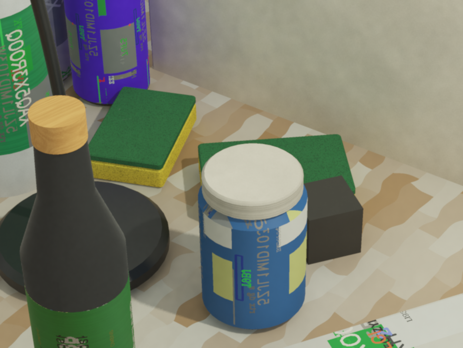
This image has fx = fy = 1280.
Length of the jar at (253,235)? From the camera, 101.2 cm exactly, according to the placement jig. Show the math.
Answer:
Distance from the camera: about 101.2 cm (as stated)
Edge pixels: (252, 143), (252, 329)
Apparent size = 329 - 143 = 186 px
True size = distance from the camera * apparent size / focal length = 101.2 * 186 / 1280 = 14.7 cm
